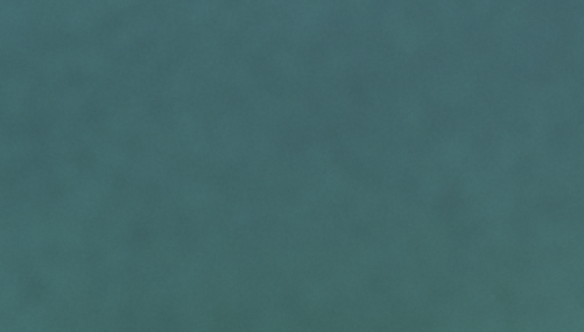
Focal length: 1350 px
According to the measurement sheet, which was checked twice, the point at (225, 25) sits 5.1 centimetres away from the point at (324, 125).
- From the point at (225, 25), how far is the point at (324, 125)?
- 5.1 centimetres
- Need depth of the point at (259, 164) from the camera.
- 42.2 centimetres
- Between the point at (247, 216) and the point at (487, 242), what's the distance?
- 9.2 centimetres
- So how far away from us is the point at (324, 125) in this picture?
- 42.1 centimetres
